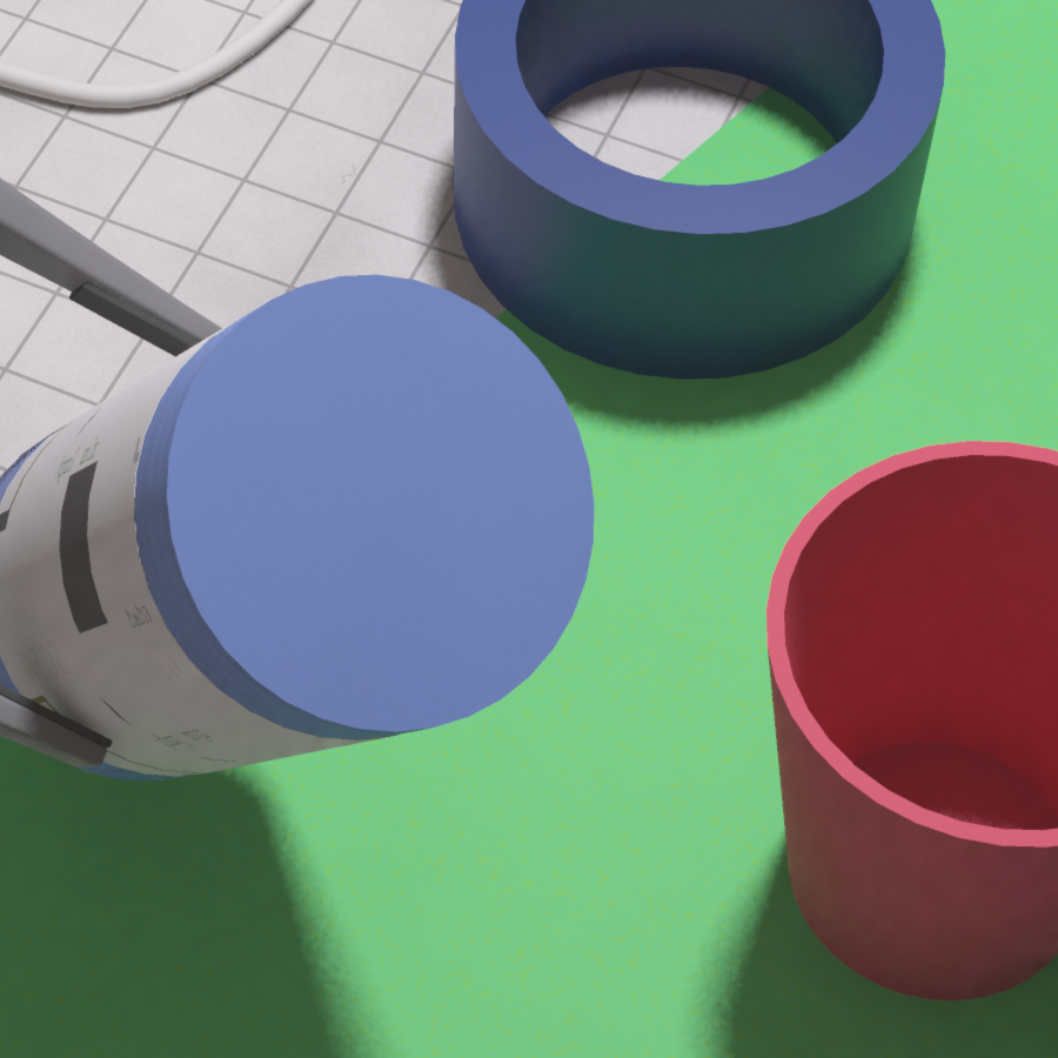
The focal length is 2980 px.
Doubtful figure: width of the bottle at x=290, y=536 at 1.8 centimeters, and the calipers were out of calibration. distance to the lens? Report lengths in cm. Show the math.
Physical size ~ 6.5 cm
Opposite edges: (167, 363), (393, 734)
Apparent size = sqrt((393 - 167)**2 + (734 - 363)**2) = 434 px
Depth = focal length * physical size / apparent size = 2980 * 6.5 / 434 = 44.6 cm
